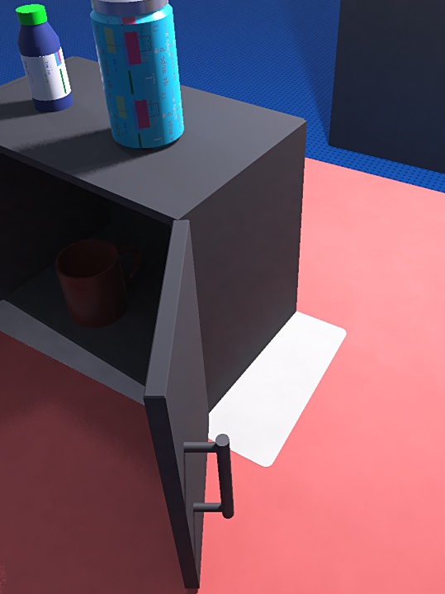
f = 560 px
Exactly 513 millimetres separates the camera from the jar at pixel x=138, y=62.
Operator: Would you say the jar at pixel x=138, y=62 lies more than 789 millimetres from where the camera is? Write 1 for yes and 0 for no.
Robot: 0
